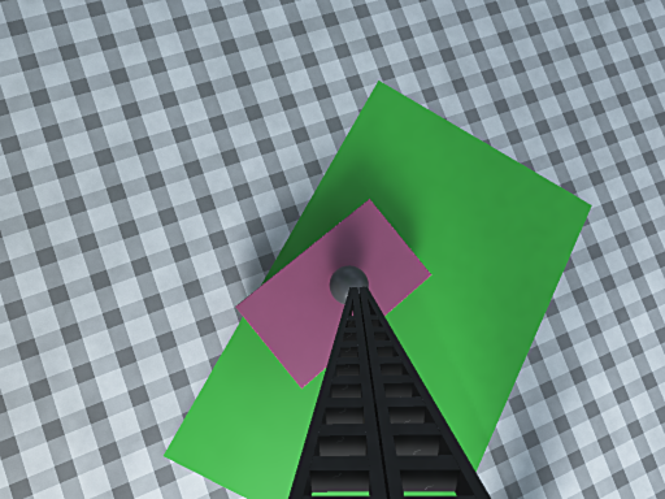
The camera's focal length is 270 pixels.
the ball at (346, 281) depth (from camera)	27.4 cm
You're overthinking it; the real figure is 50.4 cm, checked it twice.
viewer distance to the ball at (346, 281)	50.4 cm
